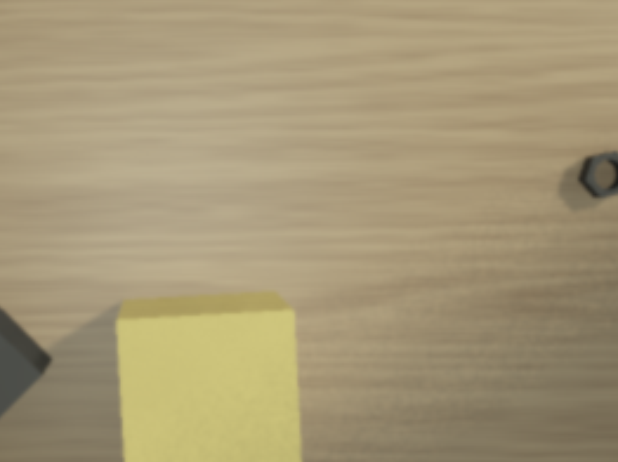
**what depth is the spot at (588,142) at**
24.3 cm

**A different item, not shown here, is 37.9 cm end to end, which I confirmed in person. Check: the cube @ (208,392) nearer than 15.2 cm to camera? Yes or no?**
No

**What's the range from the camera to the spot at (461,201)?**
24 cm

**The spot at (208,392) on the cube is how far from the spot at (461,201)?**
7.7 cm

